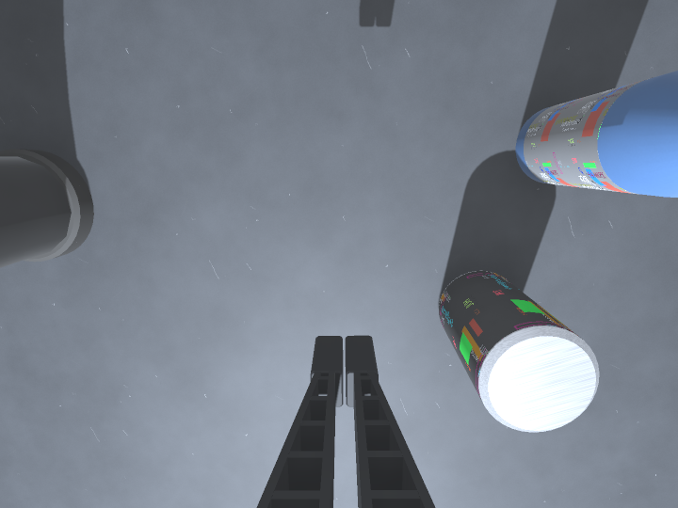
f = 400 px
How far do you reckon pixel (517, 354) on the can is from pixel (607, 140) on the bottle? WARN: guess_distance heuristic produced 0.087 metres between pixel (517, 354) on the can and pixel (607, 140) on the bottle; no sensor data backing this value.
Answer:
Straight line: 0.117 metres.
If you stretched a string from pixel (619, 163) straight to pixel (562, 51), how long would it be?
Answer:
0.149 metres
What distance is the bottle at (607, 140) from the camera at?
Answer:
It's 0.196 metres away.
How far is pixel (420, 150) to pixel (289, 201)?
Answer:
Close to 0.112 metres.
